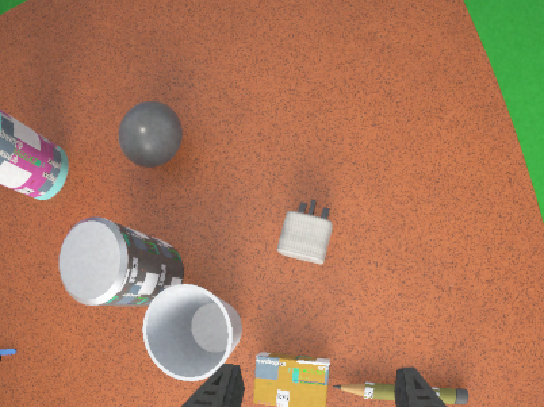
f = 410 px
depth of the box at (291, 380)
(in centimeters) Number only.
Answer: 33.2
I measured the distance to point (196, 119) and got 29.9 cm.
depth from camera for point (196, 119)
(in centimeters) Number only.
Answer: 29.9
